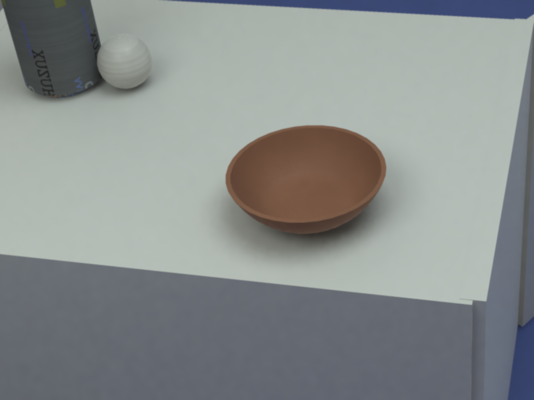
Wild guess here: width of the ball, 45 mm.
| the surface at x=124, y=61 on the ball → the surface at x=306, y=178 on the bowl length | 176 mm |
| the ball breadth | 39 mm |
